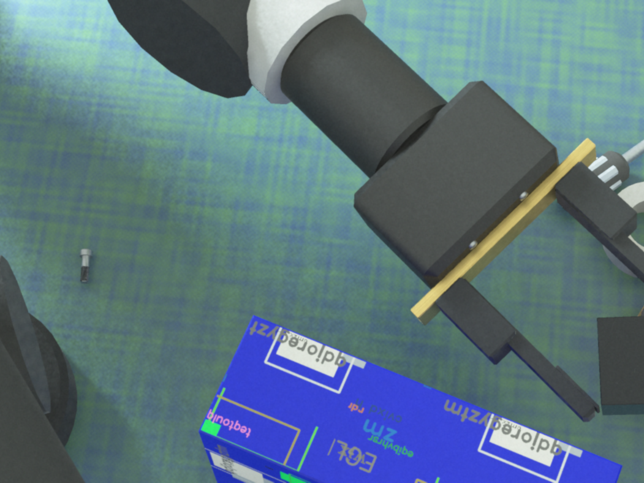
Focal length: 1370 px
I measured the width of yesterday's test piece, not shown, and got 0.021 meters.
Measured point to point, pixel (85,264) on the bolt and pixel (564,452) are 0.349 meters apart.
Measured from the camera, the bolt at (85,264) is 0.812 meters away.
